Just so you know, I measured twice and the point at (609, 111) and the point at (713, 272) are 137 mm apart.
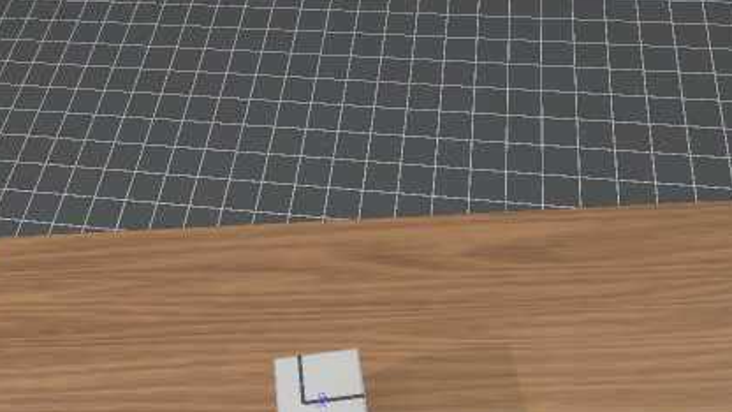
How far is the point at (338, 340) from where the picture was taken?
407 mm.

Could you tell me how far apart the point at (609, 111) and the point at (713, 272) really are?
137 mm.

